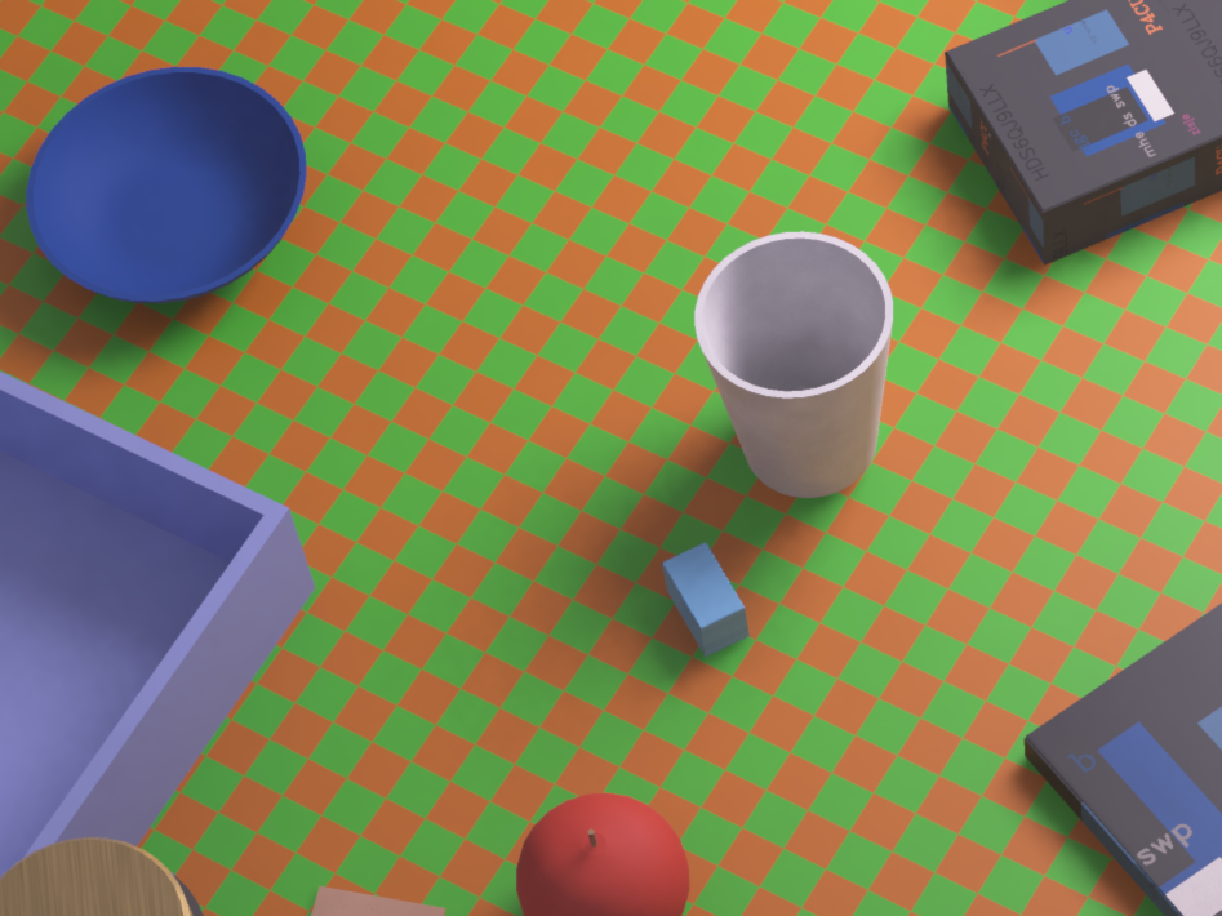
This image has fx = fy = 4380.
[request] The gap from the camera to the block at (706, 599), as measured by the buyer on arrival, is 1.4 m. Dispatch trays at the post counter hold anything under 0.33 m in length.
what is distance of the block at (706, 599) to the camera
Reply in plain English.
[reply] The depth is 1.4 m.
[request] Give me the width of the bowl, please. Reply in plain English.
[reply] 0.1 m
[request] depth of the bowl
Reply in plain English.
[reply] The camera is 1.5 m from the bowl.
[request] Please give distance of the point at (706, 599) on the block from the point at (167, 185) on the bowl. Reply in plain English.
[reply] It comes to 0.3 m.
